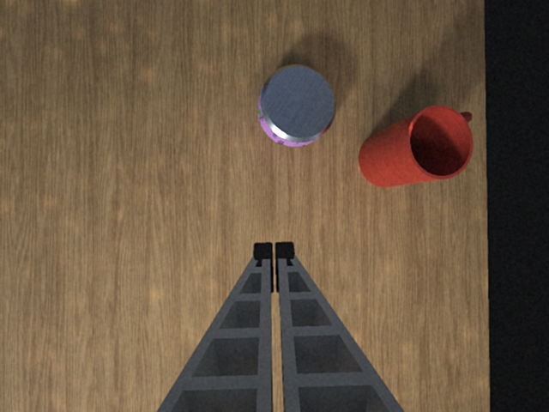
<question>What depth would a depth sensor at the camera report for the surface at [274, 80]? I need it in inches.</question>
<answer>13 inches</answer>
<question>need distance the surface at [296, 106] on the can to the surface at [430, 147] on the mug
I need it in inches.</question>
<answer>6.2 inches</answer>
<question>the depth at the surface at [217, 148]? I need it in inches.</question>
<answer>13.9 inches</answer>
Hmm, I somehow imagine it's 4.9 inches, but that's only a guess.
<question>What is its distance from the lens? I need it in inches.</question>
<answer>13.9 inches</answer>
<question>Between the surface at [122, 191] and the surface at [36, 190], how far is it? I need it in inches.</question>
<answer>3.2 inches</answer>
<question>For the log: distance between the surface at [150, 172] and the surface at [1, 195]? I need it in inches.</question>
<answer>5.7 inches</answer>
